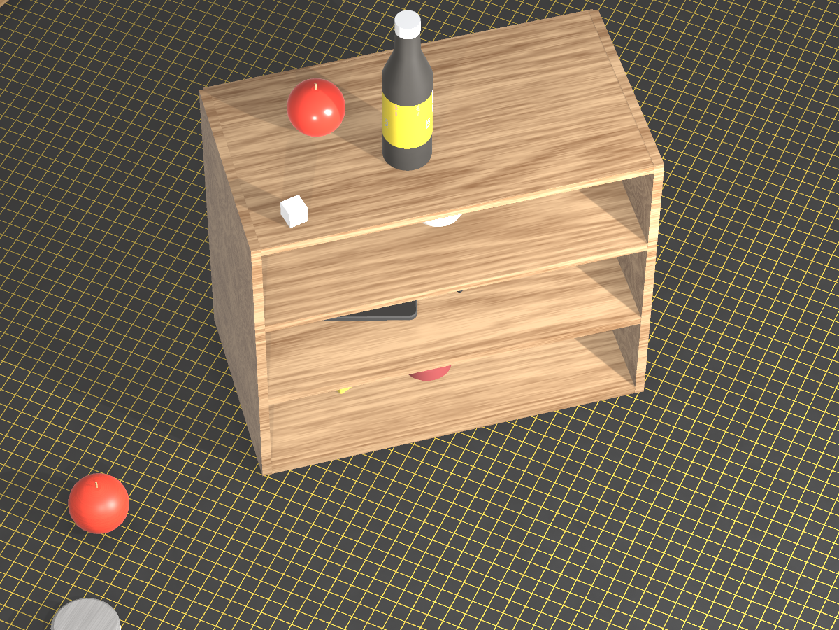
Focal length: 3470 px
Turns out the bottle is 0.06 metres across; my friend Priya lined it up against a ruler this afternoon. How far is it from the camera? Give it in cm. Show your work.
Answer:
Real size ≈ 6.0 cm (given)
Edges: (382, 90), (432, 90)
Apparent size = 432 - 382 = 50 px
Depth = focal length × real size / apparent size = 3470 × 6.0 / 50 = 416.4 cm
